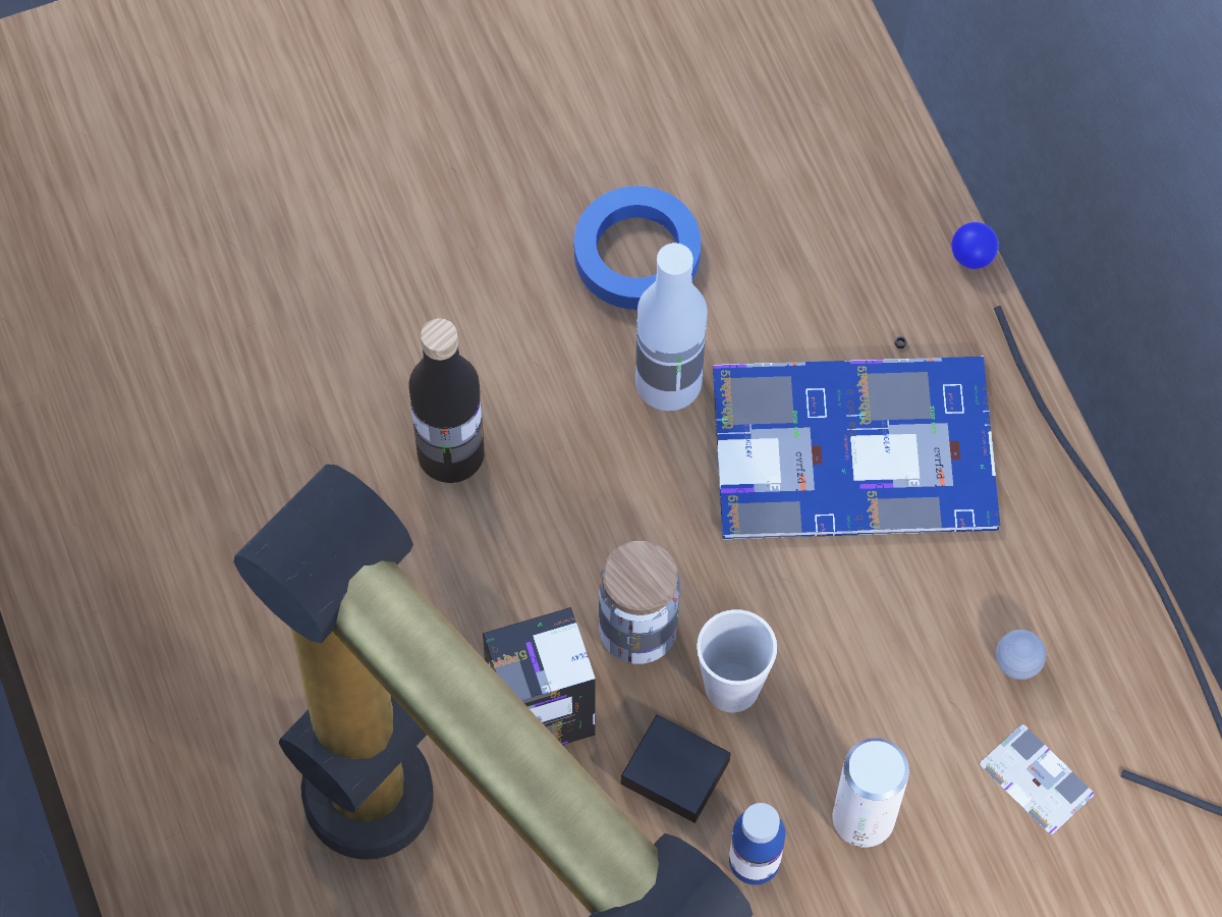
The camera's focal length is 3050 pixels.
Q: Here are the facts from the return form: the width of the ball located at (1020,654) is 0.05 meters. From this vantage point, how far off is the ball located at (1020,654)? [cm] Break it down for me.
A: True span ≈ 5.0 cm, as given
Endpoints: (996, 654), (1045, 654)
Apparent span = 1045 − 996 = 49 px
Distance from the camera = focal length × true span / apparent span = 3050 × 5.0 / 49 = 311.2 cm
